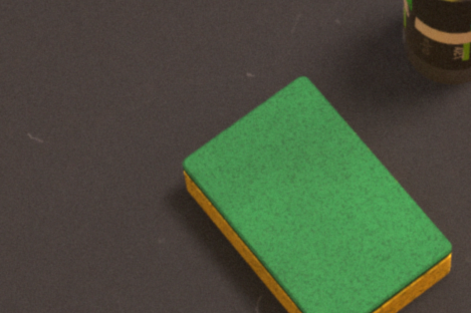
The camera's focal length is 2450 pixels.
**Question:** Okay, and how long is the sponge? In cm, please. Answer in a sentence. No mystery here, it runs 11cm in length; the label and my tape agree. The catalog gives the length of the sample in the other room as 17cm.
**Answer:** Along its longest axis, the sponge measures 11 cm.

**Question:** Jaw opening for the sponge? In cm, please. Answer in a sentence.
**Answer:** The width of the sponge is 7.3 cm.

